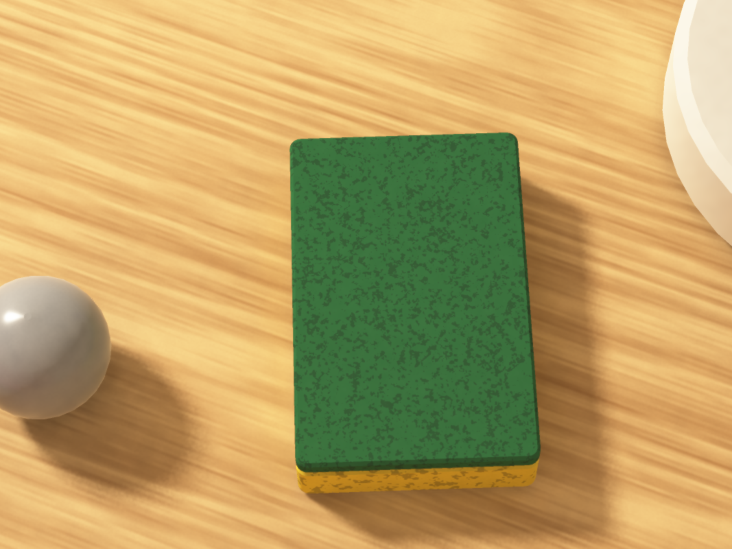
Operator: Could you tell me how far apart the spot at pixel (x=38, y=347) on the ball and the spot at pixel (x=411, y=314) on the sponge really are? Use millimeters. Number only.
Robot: 110
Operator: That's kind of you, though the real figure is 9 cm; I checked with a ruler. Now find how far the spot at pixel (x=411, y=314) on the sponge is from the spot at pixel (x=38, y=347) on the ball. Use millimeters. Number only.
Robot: 90
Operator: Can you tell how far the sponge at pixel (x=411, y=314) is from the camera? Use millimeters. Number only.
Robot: 503
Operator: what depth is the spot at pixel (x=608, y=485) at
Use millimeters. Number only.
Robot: 504
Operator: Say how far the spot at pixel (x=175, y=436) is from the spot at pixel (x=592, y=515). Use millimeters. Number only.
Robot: 104
